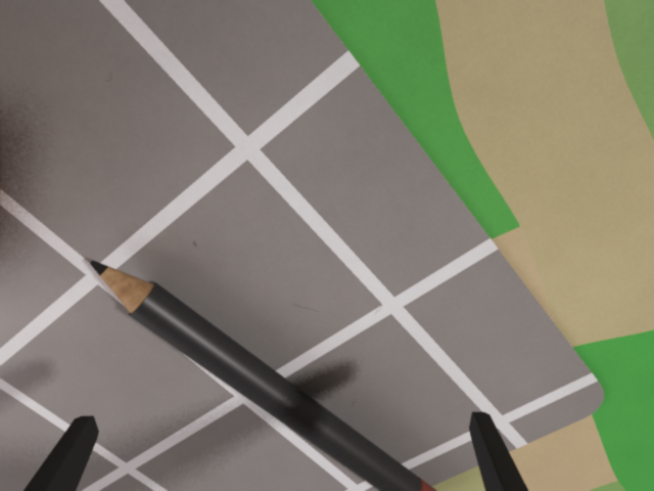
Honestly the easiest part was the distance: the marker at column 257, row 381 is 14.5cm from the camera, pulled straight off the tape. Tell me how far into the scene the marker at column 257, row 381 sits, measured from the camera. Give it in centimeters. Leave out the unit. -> 14.5
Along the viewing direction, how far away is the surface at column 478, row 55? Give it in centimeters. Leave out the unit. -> 10.9
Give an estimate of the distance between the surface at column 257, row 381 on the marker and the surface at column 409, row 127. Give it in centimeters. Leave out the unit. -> 8.2
